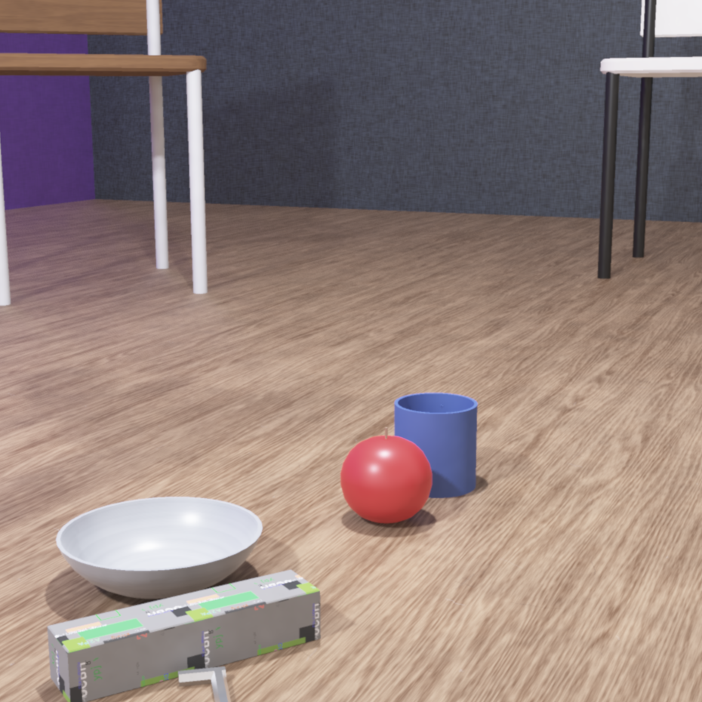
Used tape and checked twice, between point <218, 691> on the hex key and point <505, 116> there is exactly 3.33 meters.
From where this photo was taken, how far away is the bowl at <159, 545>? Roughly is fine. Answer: Depth: 0.97 meters.
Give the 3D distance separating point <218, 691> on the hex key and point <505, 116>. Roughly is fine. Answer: Straight line: 3.33 meters.
